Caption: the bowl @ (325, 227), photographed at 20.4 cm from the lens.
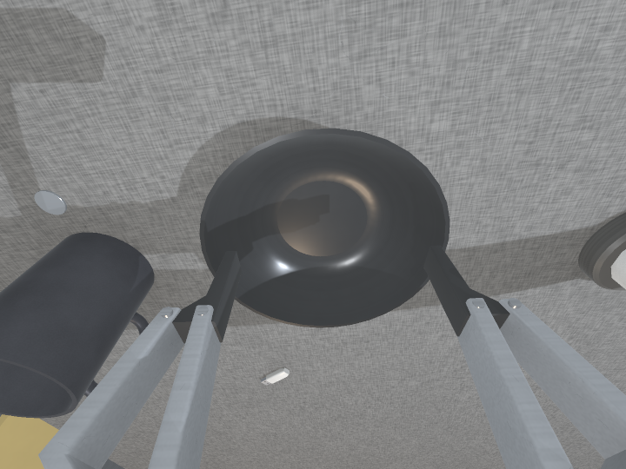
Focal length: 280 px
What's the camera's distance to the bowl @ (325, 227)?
According to the information above, 20.4 cm.
